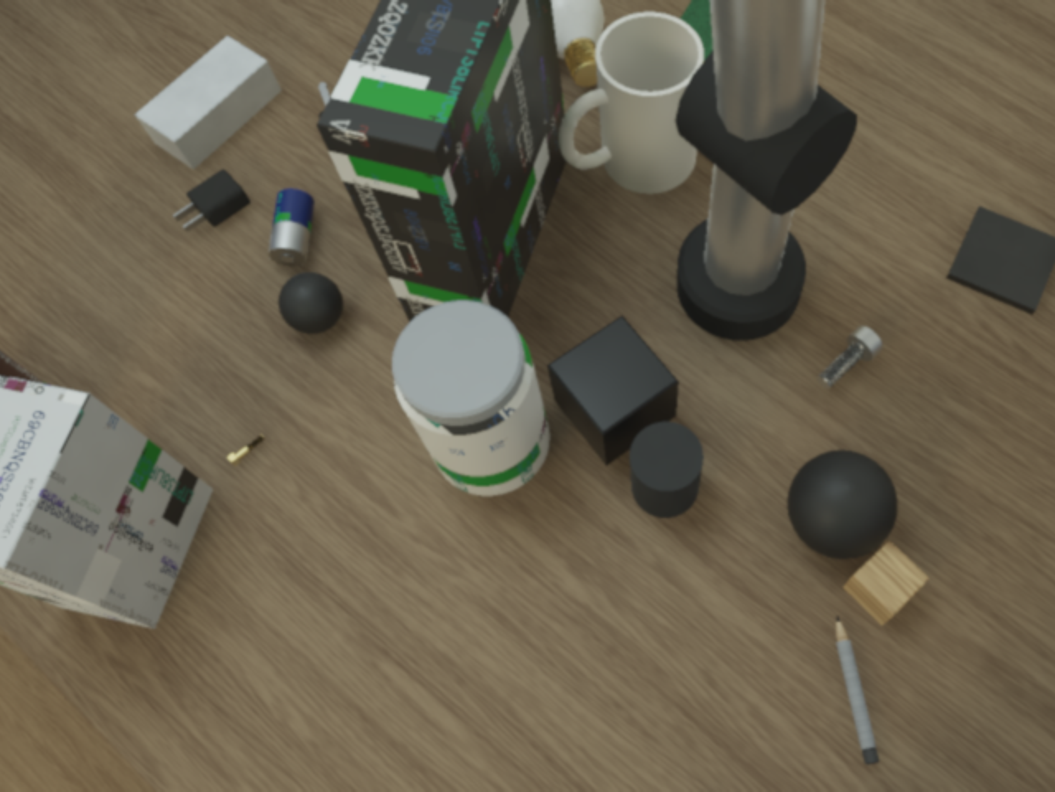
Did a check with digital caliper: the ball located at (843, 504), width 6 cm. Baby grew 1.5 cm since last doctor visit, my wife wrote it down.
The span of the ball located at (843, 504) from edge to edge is 6 cm.
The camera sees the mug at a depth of 60 cm.
